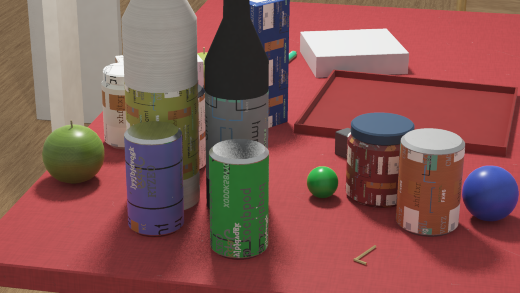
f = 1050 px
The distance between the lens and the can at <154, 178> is 1.187 m.
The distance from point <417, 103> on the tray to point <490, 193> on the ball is 0.428 m.
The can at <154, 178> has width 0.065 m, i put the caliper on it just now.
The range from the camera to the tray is 1.645 m.
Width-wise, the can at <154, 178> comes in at 0.065 m.
